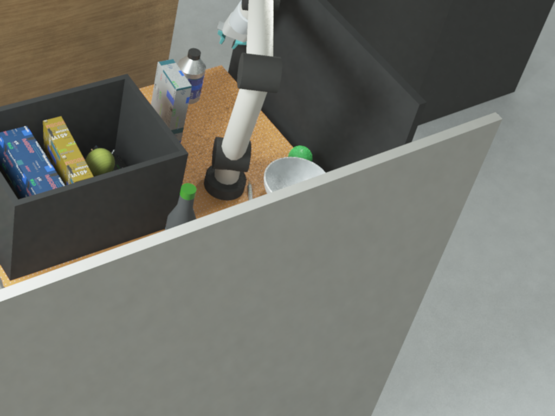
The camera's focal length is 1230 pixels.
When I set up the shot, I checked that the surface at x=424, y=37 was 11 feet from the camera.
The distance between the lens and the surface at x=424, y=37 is 11 feet.
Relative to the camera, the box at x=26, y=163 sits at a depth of 6.6 feet.
